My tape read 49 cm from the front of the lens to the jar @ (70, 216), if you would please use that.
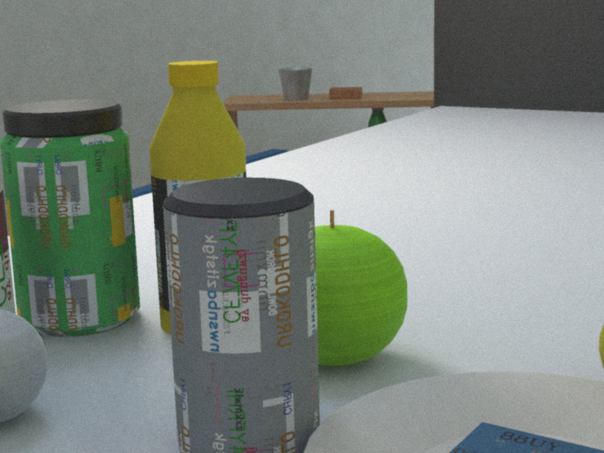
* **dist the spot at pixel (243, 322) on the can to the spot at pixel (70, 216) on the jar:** 18 cm
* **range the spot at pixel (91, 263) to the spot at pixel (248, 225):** 19 cm
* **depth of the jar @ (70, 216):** 49 cm
